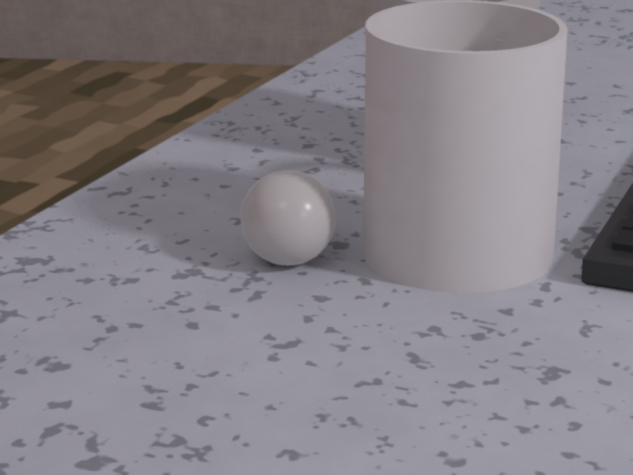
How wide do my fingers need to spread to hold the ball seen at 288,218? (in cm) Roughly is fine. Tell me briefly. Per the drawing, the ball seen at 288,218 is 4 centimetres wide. From what you told me, 4 centimetres.
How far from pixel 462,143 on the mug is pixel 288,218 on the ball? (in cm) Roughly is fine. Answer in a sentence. I get 8 centimetres.
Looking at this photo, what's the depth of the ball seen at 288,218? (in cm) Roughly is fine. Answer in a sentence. The depth is 68 centimetres.
